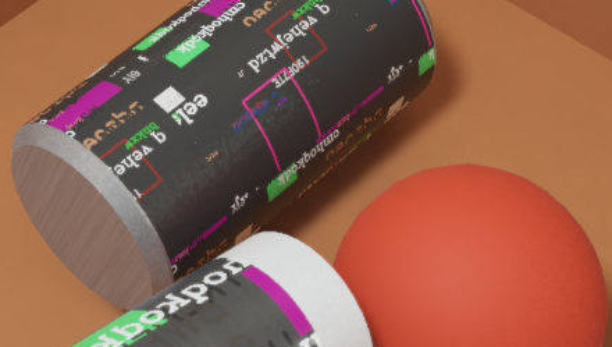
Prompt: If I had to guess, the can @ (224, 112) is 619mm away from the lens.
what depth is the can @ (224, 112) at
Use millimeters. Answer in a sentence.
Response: The camera sees the can @ (224, 112) at a depth of 512mm.

